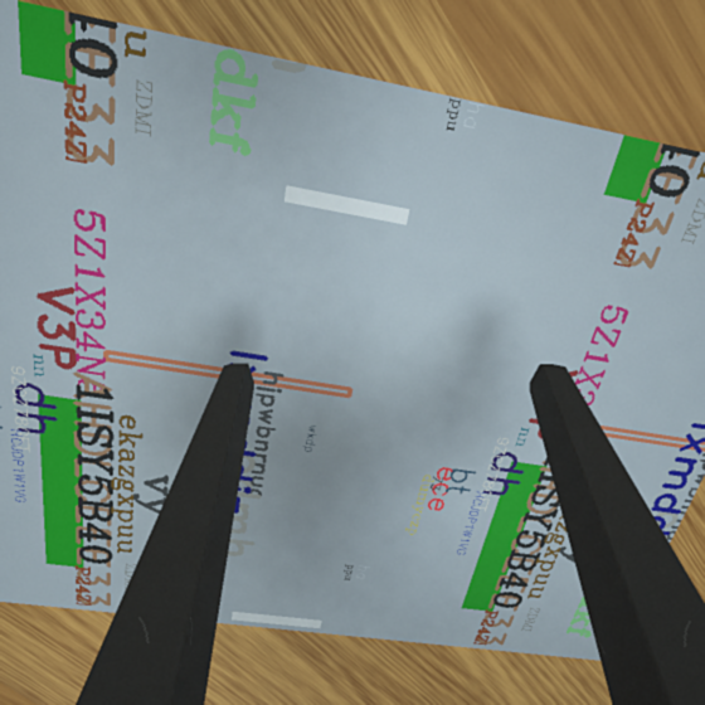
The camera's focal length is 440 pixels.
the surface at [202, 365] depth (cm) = 14.8
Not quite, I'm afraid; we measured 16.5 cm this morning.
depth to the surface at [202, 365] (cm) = 16.5
